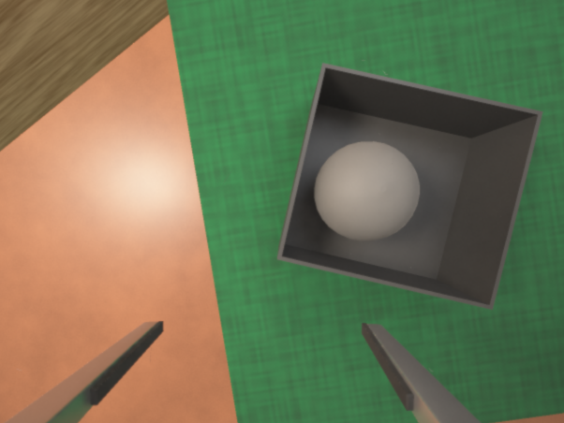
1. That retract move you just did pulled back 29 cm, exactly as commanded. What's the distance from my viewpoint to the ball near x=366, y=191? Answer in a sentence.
The ball near x=366, y=191 sits about 13.9 cm away.
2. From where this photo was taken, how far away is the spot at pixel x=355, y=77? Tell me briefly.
15.4 cm, roughly.
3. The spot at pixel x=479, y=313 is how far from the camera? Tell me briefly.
Depth: 21 cm.
